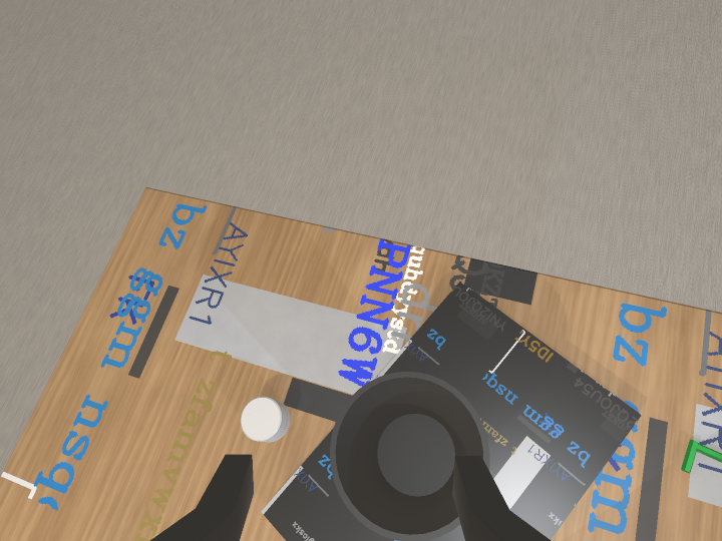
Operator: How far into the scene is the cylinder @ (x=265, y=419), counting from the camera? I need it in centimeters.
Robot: 33 cm
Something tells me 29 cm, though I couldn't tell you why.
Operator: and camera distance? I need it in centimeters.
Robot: 33 cm
